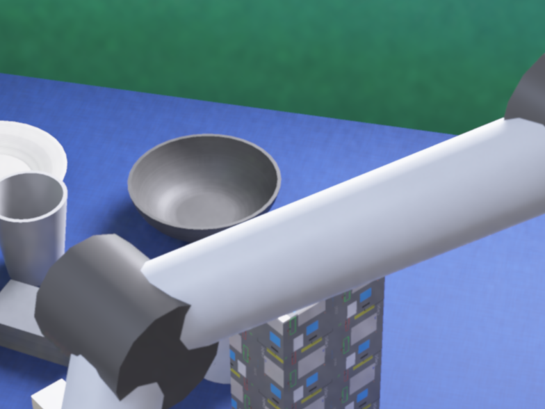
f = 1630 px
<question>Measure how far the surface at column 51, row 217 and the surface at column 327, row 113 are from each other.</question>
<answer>0.424 m</answer>
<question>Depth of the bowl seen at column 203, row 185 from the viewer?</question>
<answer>1.455 m</answer>
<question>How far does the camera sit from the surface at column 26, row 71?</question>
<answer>1.715 m</answer>
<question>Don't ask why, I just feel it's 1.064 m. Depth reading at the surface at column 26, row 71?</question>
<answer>1.715 m</answer>
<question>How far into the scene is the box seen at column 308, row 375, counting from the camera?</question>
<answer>1.155 m</answer>
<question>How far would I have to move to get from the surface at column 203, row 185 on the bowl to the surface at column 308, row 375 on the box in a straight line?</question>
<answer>0.342 m</answer>
